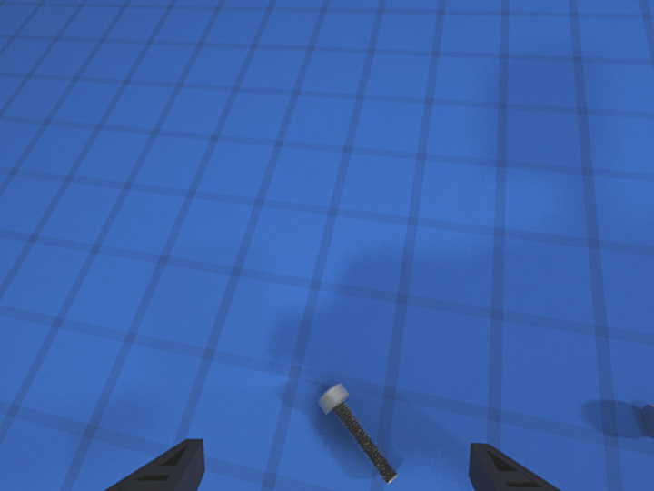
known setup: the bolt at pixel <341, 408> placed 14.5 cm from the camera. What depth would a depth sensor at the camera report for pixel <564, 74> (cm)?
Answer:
21.5 cm
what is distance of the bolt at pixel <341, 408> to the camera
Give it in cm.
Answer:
14.5 cm
